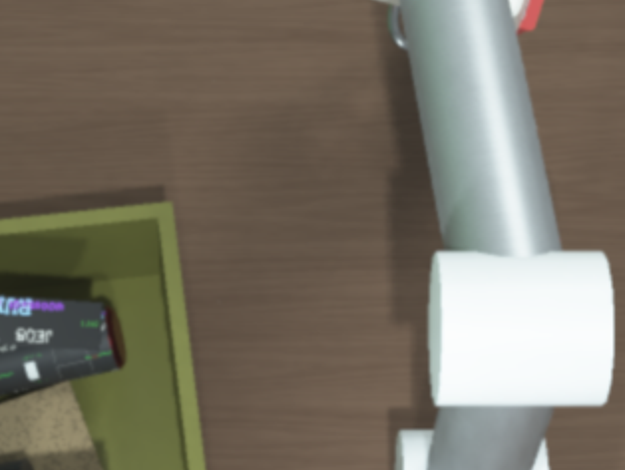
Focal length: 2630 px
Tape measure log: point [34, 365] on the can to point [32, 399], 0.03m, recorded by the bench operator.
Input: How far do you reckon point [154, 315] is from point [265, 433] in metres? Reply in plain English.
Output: 0.12m
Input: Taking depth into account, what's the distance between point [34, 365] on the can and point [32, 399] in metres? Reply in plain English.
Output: 0.03m
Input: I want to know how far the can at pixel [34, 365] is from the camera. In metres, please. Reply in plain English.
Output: It's 1.82m away.
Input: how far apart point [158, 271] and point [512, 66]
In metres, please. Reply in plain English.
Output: It comes to 0.44m.
